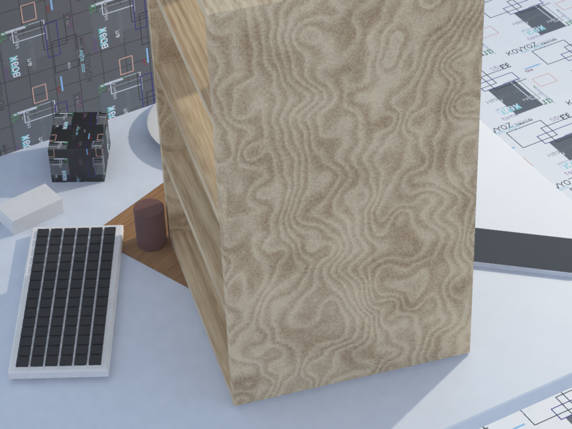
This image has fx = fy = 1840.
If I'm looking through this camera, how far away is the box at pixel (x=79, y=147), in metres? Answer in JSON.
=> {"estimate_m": 2.69}
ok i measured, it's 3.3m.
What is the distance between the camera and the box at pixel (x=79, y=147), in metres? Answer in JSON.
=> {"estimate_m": 3.3}
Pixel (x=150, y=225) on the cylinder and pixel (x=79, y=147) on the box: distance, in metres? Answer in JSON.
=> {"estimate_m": 0.26}
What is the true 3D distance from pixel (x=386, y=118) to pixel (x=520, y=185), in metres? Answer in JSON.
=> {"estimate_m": 0.74}
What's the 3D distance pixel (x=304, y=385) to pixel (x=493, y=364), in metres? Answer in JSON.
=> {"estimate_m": 0.3}
